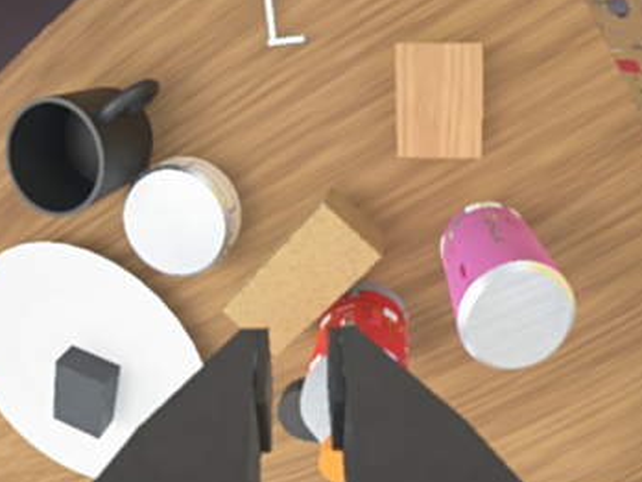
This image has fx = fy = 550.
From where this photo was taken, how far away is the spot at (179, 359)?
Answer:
44.2 cm.
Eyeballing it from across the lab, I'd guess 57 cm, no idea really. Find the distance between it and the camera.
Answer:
44.2 cm.
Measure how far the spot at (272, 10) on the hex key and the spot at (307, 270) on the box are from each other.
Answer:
17.8 cm.
